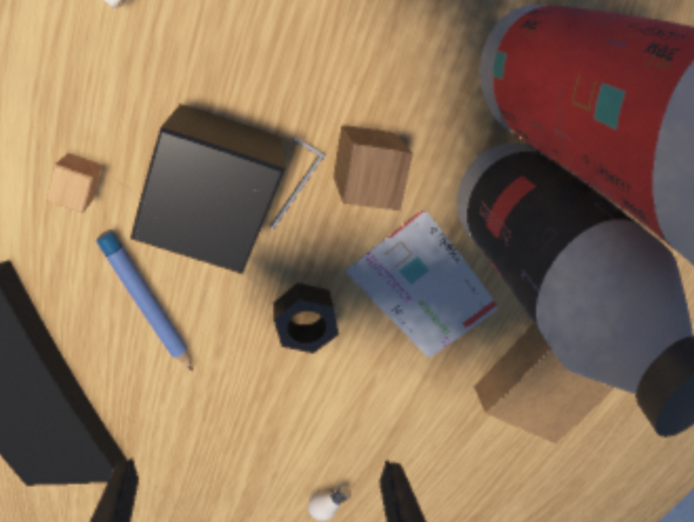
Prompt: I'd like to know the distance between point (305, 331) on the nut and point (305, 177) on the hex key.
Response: ~88 mm

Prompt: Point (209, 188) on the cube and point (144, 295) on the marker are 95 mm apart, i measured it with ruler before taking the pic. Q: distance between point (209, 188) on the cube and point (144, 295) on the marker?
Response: 95 mm

